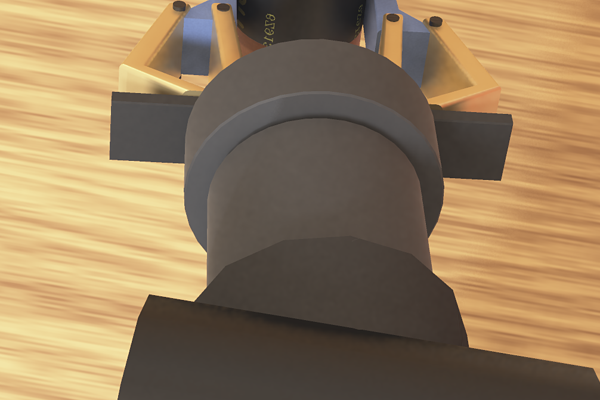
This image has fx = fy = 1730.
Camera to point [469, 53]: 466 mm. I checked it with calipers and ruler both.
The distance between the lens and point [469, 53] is 466 mm.
